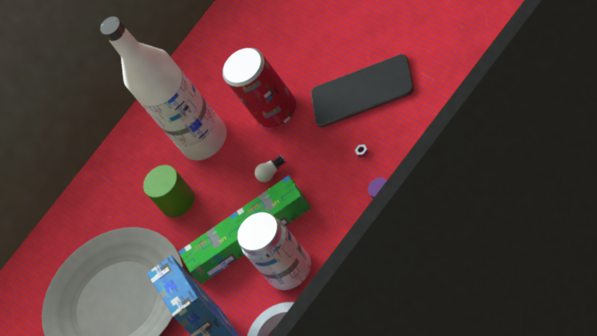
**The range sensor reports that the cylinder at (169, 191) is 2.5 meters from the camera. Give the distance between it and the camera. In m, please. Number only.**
2.5

